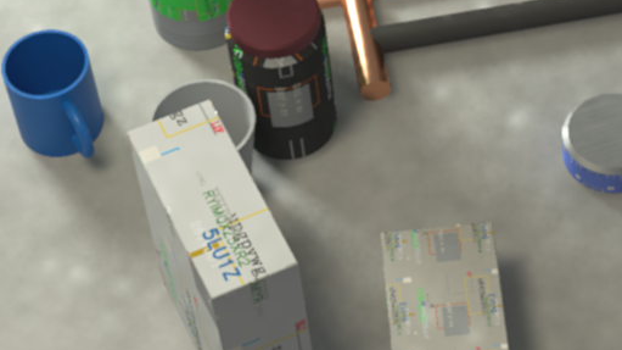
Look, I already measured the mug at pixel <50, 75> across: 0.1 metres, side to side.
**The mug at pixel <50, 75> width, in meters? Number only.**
0.1

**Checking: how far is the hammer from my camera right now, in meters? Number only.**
2.85

